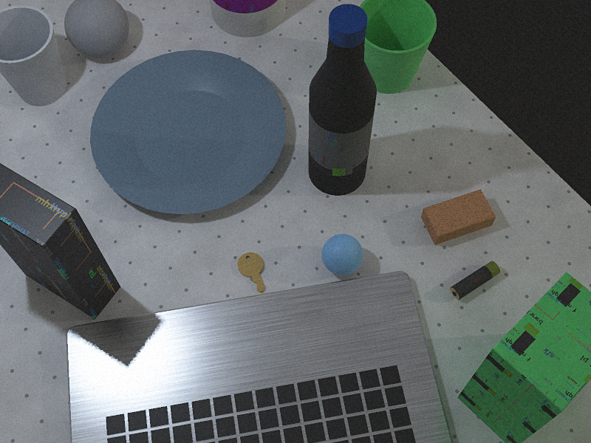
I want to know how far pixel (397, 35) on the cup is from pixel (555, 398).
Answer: Roughly 45.3 centimeters
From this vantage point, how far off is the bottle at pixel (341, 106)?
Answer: Roughly 65.6 centimeters
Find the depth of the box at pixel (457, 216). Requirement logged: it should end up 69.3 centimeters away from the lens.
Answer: Roughly 75.2 centimeters
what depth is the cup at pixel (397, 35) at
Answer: Roughly 84.5 centimeters
